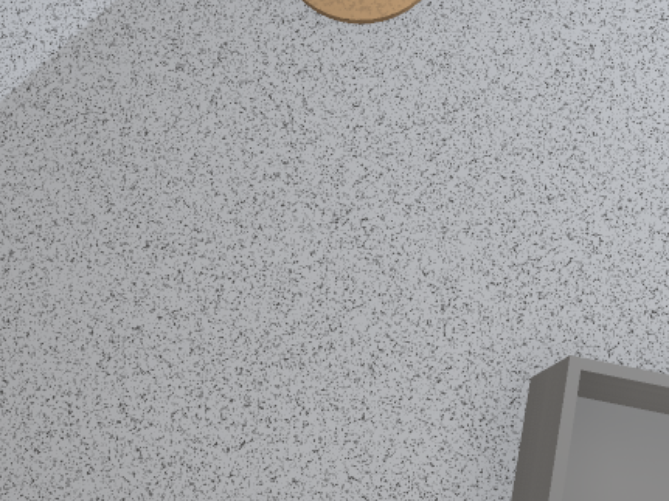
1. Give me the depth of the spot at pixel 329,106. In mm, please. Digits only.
398
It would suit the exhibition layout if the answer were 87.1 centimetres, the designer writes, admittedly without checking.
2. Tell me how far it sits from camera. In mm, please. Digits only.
398
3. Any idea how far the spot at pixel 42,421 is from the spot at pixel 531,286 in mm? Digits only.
246
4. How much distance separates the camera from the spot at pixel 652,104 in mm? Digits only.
385
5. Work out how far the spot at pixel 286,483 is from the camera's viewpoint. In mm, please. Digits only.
347
